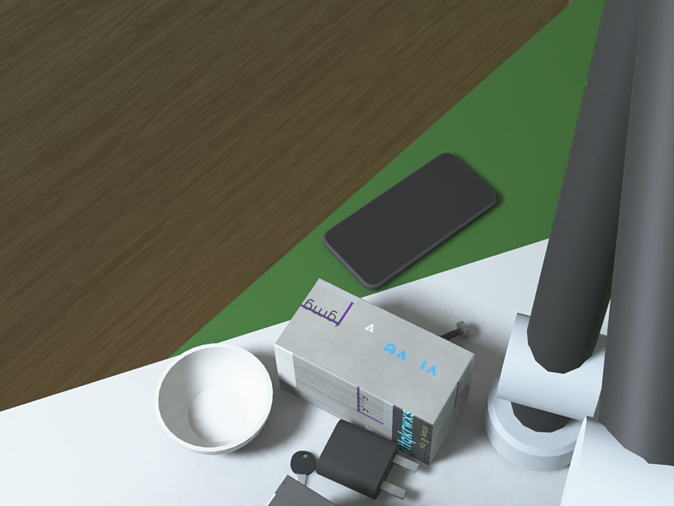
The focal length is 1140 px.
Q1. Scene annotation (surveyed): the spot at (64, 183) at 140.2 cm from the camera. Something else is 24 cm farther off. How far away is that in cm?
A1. 164.2 cm

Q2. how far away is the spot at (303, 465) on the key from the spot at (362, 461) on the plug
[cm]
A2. 5.6 cm

